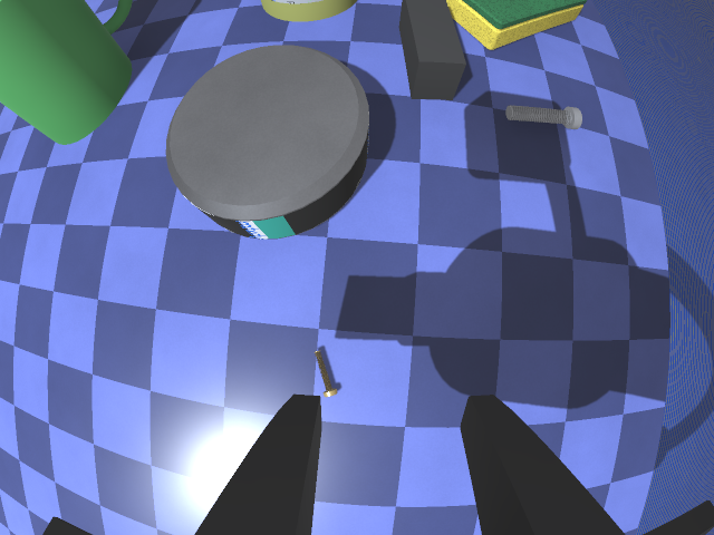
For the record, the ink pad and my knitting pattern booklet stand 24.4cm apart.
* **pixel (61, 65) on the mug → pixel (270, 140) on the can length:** 13.4cm
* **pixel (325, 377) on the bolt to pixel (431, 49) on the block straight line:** 15cm
